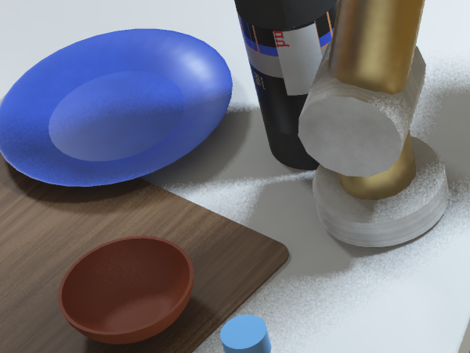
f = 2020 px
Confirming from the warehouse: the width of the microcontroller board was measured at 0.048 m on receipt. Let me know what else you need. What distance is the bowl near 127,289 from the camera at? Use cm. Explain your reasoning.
Actual size ≈ 10.9 cm
Edges: (65, 316), (191, 262)
Size in pixels = sqrt((191 - 65)^2 + (316 - 262)^2) = 137 px
Depth = focal length * actual size / size in pixels = 2020 * 10.9 / 137 = 160.7 cm
